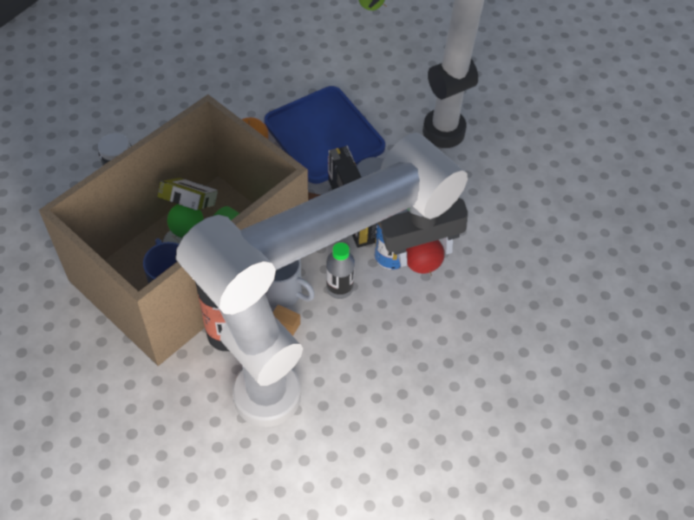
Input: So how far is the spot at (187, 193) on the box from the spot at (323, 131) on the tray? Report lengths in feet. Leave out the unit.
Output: 1.3
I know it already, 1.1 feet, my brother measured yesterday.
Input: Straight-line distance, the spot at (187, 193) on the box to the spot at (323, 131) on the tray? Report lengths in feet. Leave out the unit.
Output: 1.1
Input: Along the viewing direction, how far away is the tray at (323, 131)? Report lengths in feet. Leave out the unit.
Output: 5.3
